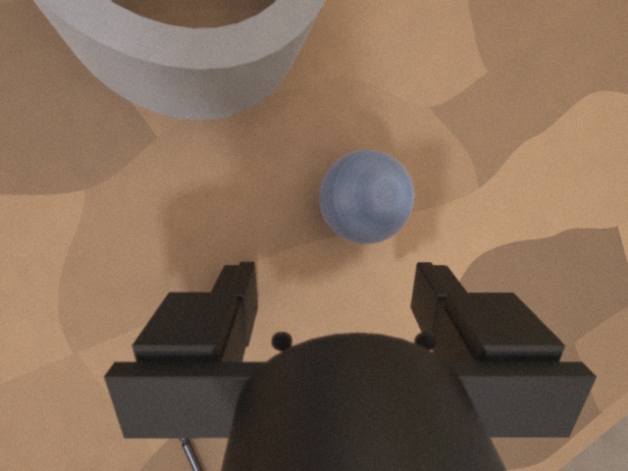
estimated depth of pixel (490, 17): 7.3 inches
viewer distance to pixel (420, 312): 5.3 inches
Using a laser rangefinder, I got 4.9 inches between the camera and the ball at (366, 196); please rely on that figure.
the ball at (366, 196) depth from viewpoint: 4.9 inches
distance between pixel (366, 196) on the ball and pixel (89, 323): 4.6 inches
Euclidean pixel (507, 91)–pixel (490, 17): 1.6 inches
